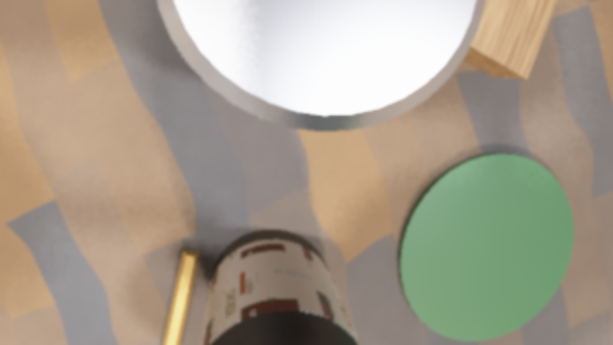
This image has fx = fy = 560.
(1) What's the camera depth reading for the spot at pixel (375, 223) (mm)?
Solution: 235 millimetres
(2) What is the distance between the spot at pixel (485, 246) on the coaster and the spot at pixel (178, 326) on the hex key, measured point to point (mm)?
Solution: 139 millimetres
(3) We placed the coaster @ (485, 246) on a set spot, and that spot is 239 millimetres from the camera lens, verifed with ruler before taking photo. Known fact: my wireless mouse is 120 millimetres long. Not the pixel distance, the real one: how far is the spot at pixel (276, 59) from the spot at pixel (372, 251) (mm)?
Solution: 143 millimetres
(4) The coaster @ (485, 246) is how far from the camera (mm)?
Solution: 239 millimetres
